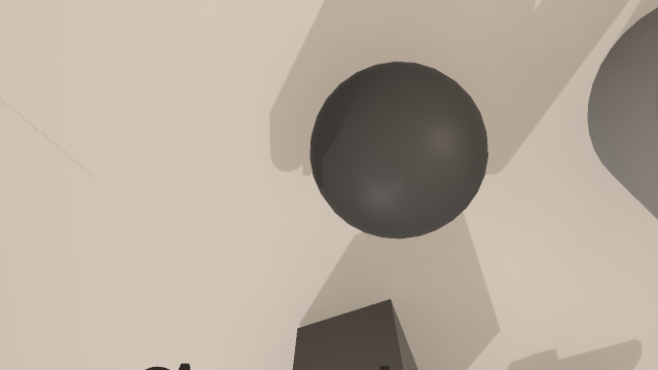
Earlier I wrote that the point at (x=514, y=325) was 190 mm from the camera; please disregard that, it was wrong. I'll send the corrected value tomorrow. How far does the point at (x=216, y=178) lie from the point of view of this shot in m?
0.154 m
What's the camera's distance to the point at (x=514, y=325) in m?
0.17 m
